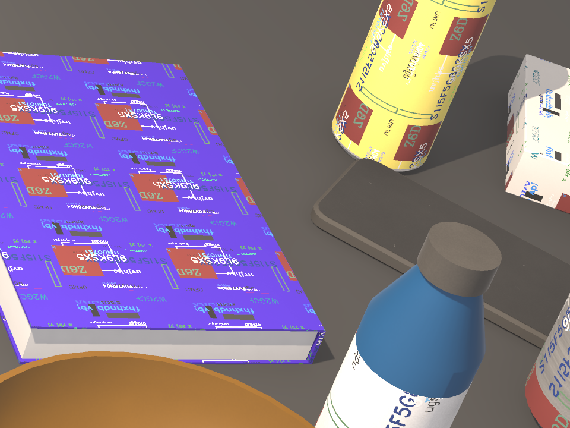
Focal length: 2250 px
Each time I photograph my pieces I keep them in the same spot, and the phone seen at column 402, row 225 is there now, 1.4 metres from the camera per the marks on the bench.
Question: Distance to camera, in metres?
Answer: 1.4 metres

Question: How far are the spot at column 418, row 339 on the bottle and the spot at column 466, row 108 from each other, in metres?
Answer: roughly 0.501 metres

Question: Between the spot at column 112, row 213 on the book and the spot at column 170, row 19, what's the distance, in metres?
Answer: roughly 0.284 metres

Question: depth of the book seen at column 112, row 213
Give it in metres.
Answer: roughly 1.281 metres

